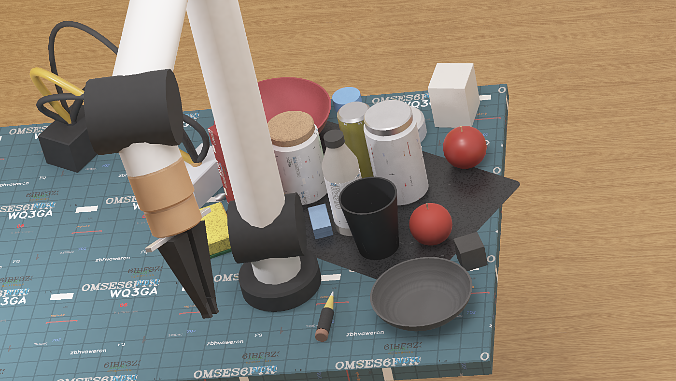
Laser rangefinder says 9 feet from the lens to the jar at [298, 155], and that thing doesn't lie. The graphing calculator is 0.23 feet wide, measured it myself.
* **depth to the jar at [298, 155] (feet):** 9
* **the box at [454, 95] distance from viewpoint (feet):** 9
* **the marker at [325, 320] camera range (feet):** 9
